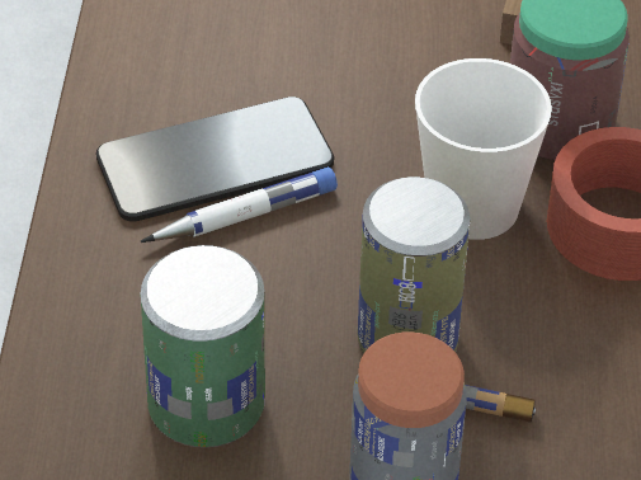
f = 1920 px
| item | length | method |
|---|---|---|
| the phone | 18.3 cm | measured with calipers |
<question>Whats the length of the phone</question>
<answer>18.3 cm.</answer>
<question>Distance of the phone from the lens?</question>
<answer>158.1 cm.</answer>
